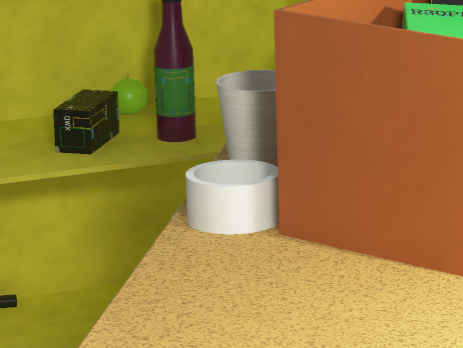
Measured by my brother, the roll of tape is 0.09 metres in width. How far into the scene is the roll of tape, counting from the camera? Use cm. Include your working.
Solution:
Actual size: about 9.0 cm (your figure)
Edge pixels: (187, 197), (277, 197)
Size in pixels = 277 - 187 = 90 px
Focal length: about 2270 px
Distance from the camera = focal length * actual size / size in pixels = 2270 * 9.0 / 90 = 227.0 cm
